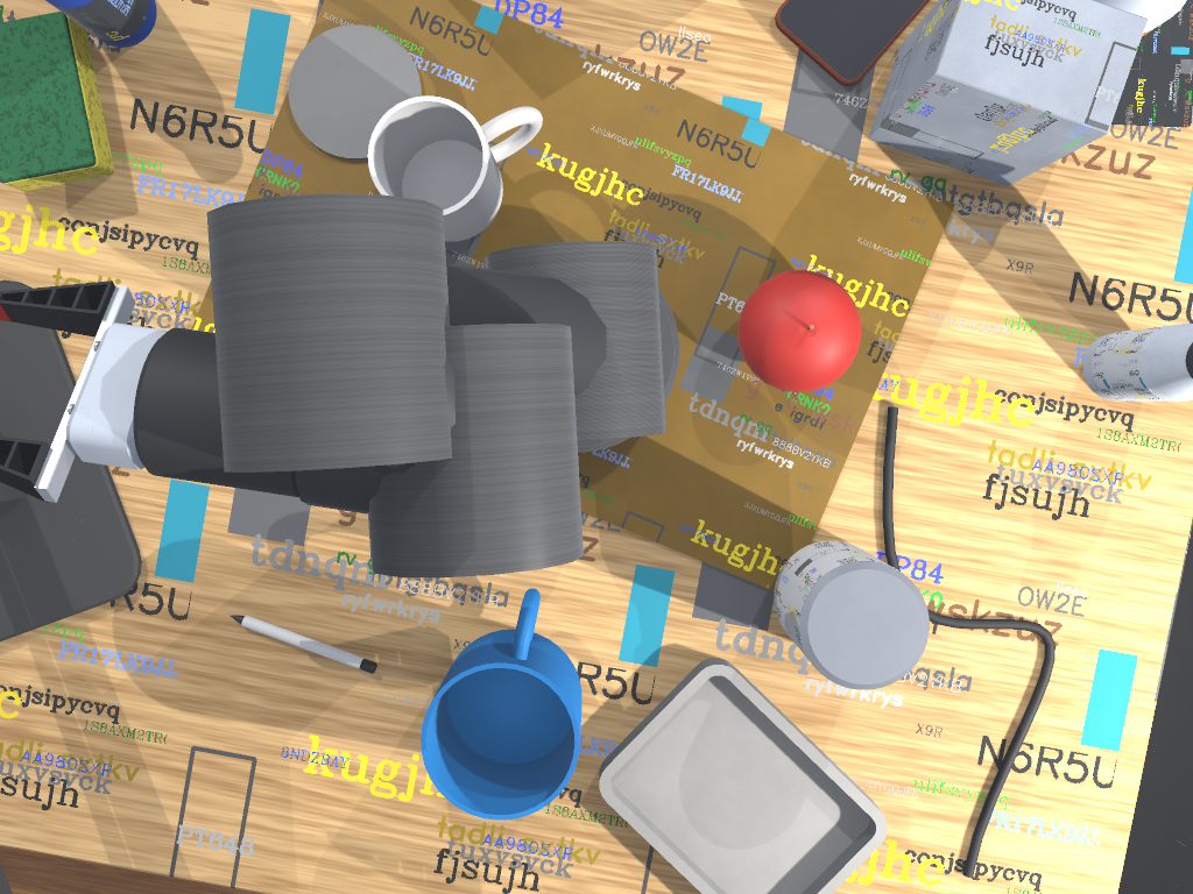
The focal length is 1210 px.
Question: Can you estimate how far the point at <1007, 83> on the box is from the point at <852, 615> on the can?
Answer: ~11.7 inches

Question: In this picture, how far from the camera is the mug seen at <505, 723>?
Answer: ~31.4 inches

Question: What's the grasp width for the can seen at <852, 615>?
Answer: ~2.8 inches

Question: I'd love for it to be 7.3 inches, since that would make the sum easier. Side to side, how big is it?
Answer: ~2.8 inches

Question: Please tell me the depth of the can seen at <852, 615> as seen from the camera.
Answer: ~27 inches

